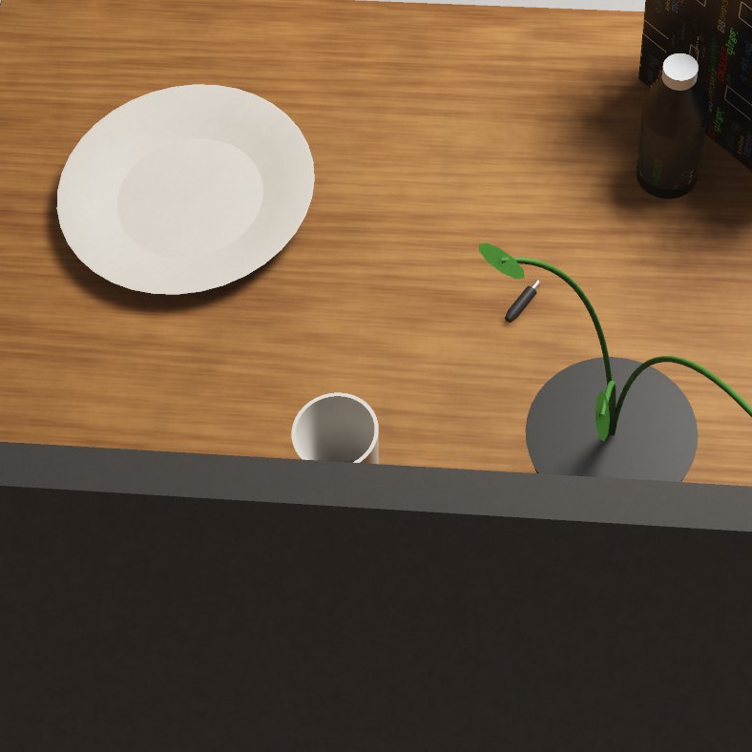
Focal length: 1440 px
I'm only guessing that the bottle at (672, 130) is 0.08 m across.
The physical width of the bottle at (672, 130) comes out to 0.06 m.
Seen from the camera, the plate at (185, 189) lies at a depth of 1.37 m.
